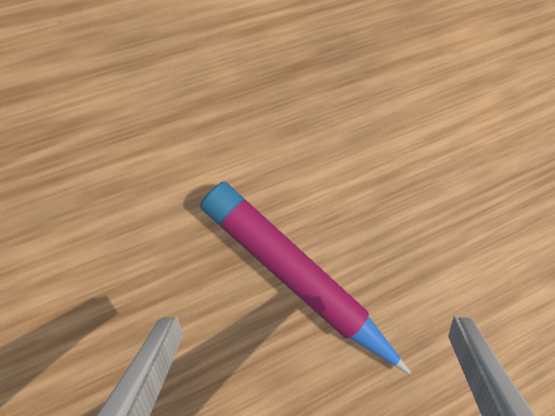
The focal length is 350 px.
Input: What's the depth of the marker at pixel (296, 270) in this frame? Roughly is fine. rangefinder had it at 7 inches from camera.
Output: 7 inches
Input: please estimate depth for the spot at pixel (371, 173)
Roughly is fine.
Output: 8 inches
